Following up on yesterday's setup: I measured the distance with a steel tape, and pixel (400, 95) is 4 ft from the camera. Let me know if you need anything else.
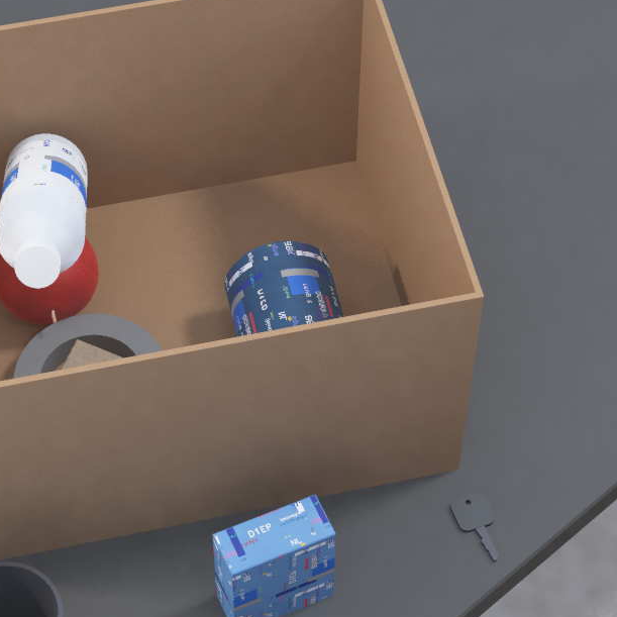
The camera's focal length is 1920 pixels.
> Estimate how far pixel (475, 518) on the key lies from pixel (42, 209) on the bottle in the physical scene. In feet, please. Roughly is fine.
1 ft.
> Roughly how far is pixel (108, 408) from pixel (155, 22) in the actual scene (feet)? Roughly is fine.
1 ft.
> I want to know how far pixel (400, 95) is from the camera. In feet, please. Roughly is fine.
4 ft.
